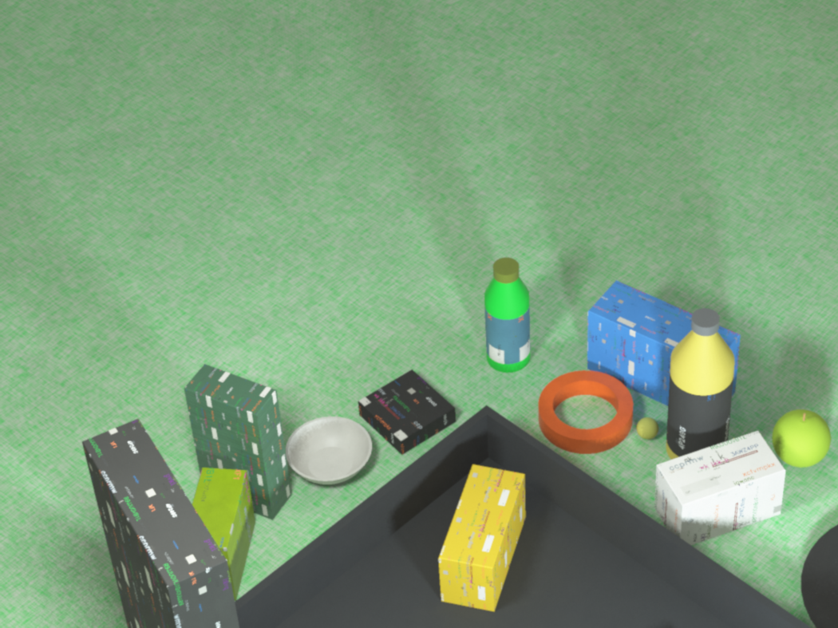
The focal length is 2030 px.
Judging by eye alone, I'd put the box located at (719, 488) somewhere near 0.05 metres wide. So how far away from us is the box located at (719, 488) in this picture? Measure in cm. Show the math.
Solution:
Real span ≈ 9.6 cm
Endpoints: (705, 448), (734, 529)
Apparent span = √((734 - 705)² + (529 - 448)²) = 86 px
Distance from the camera = focal length · real span / apparent span = 2030 · 9.6 / 86 = 226.6 cm
